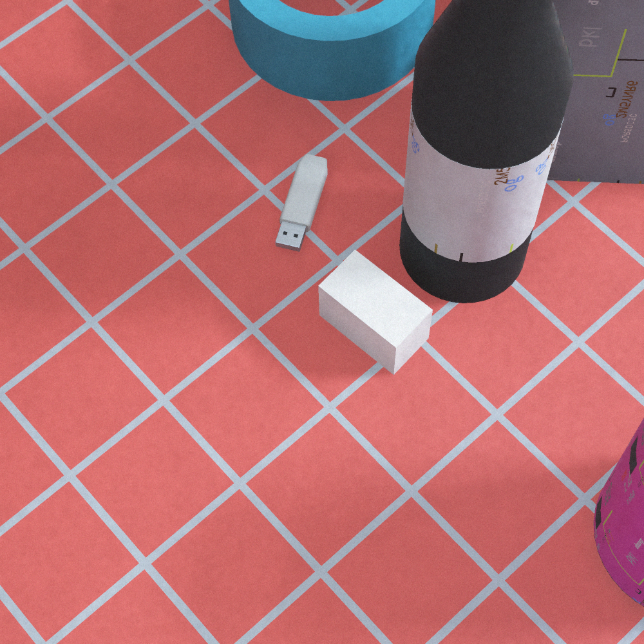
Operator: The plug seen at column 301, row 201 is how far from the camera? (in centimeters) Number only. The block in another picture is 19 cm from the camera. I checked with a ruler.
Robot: 60.9
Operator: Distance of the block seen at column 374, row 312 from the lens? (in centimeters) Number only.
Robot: 55.9
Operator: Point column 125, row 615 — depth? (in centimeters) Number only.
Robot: 53.2
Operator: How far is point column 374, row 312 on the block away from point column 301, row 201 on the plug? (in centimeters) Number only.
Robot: 8
